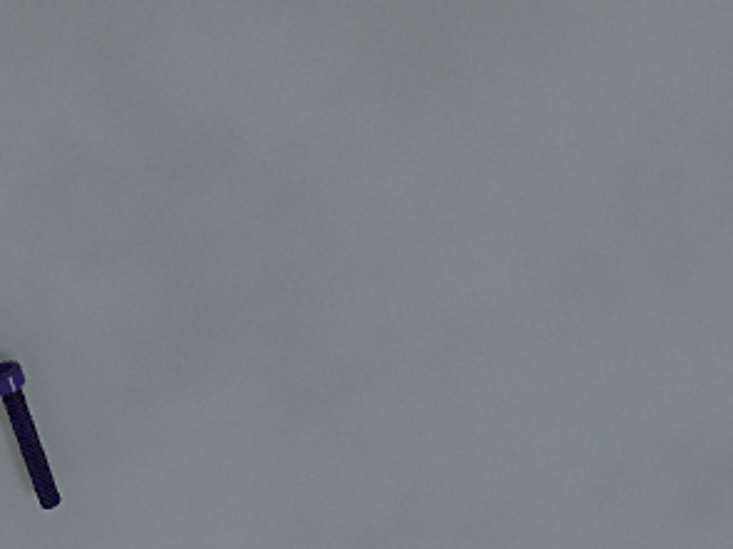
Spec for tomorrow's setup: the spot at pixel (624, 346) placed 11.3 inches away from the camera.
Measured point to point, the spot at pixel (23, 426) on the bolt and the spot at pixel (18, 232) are 1.4 inches apart.
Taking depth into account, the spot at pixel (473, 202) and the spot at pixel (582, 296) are 1.1 inches apart.
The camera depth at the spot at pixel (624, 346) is 10.2 inches.
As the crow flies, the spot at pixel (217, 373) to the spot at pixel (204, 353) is 0.2 inches.
